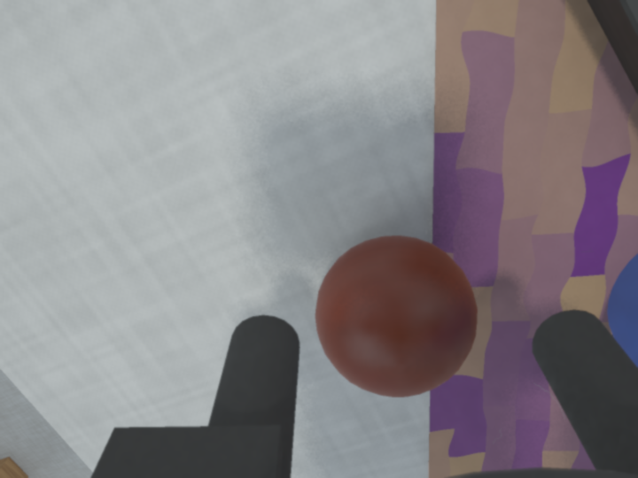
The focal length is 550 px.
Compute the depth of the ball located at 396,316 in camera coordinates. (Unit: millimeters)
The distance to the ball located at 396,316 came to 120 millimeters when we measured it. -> 120 millimeters
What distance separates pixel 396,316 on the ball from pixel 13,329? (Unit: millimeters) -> 130 millimeters
